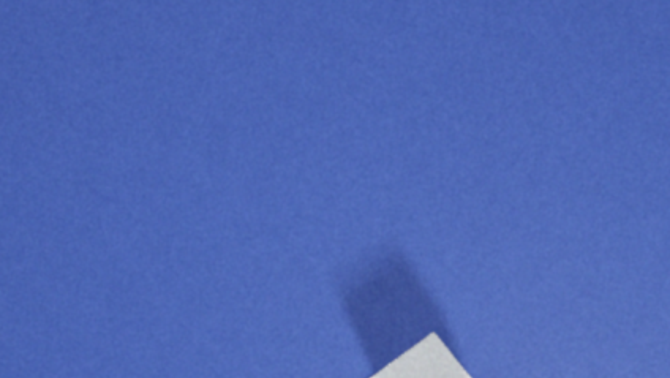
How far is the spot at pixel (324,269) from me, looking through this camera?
The depth is 255mm.
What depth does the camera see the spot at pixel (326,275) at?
255mm.
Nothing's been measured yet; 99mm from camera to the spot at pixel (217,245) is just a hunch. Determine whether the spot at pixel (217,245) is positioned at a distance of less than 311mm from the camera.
Yes
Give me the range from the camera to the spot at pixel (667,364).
The depth is 243mm.
